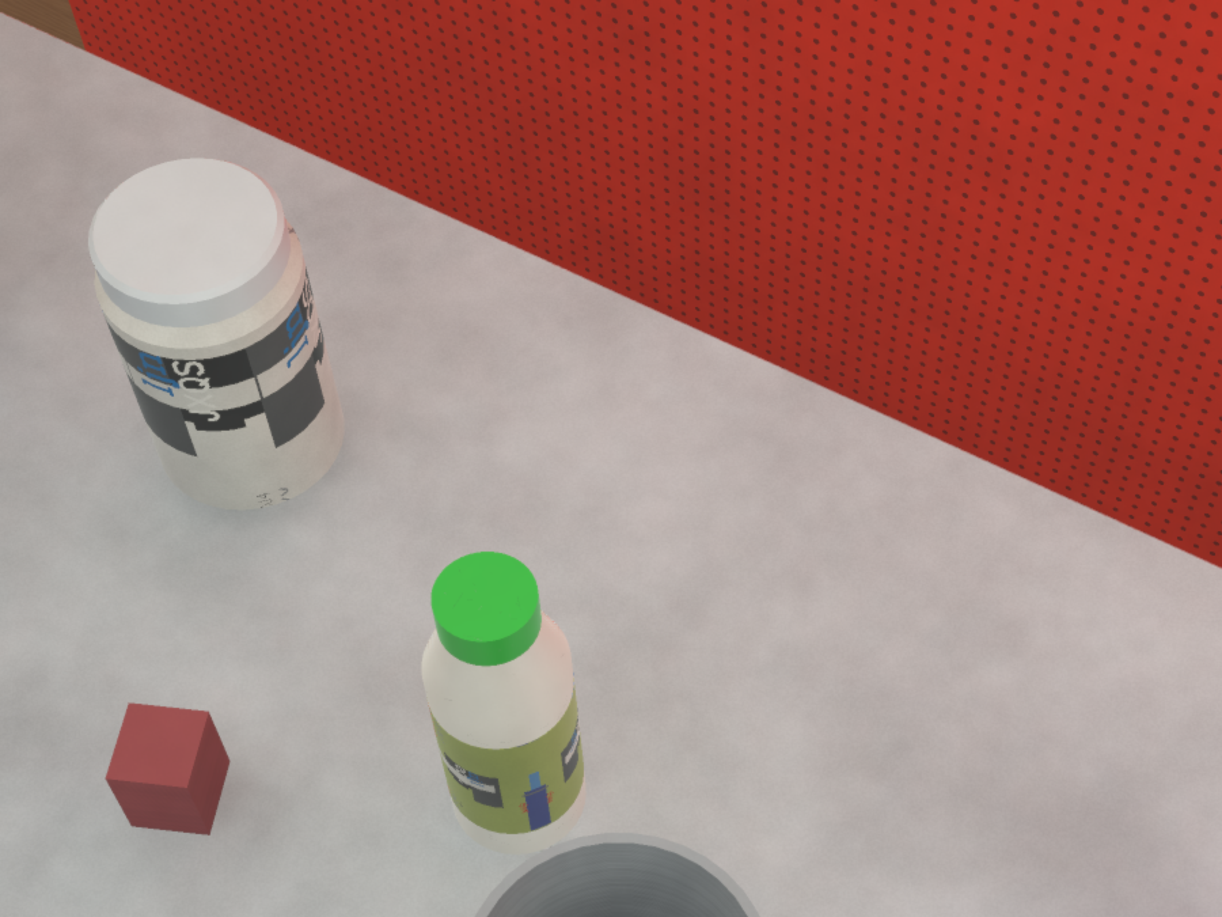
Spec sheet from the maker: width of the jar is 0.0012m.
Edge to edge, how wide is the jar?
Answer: About 0.066m, going by the photo. Is 0.0012m a typo?
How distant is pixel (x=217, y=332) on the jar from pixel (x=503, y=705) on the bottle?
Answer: approx. 0.165m
